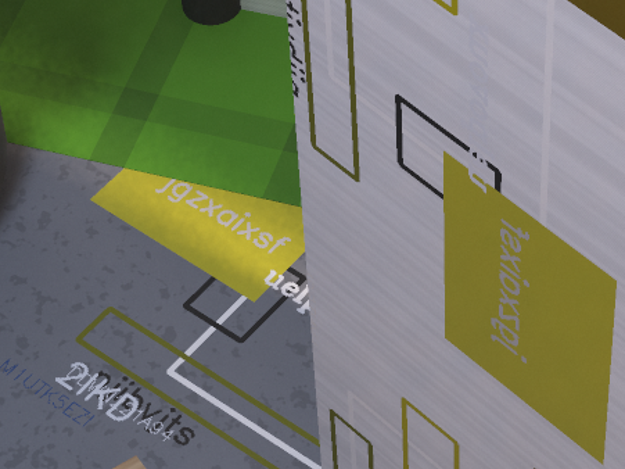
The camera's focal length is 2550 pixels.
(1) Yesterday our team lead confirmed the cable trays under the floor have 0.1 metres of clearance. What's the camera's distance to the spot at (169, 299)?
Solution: 0.739 metres
